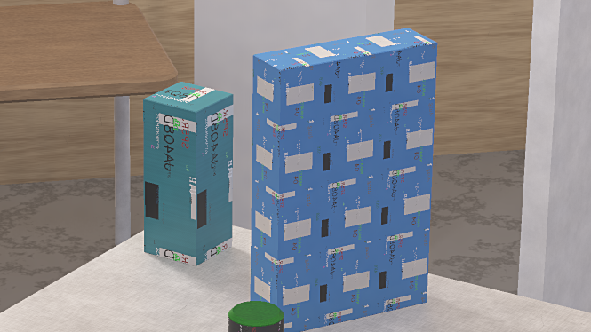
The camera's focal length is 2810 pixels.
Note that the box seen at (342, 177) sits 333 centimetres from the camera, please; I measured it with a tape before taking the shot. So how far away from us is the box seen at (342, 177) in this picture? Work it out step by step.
Depth ≈ 333.0 cm (from the question)
Answer: 333.0 cm
